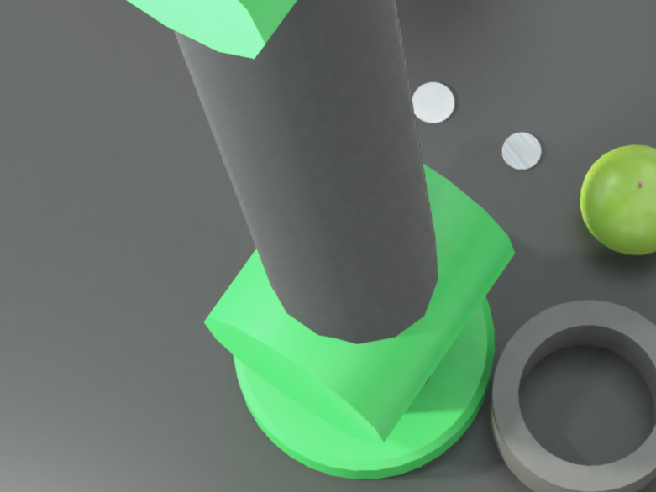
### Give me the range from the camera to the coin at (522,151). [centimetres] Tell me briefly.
The coin at (522,151) has a depth from the camera of 160 cm.

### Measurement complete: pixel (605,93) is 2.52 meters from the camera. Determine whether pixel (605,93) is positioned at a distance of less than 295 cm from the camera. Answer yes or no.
yes

